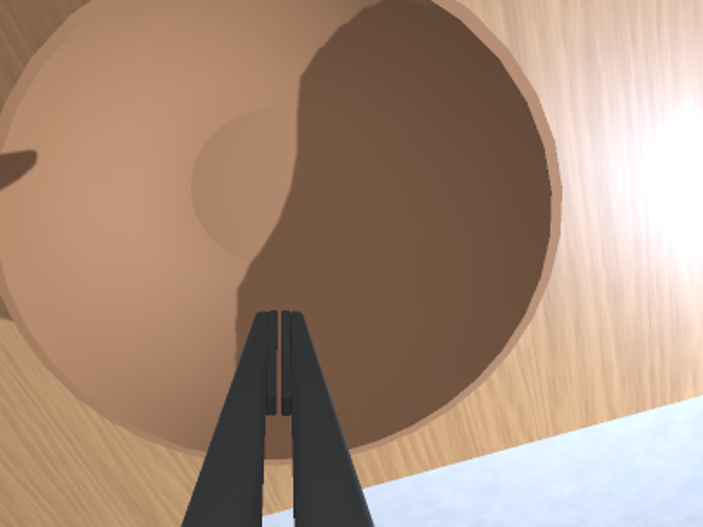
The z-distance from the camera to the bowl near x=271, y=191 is 20.5 cm.
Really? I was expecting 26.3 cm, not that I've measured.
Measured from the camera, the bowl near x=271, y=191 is 20.5 cm away.
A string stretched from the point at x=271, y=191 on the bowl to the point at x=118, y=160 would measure 5.8 cm.
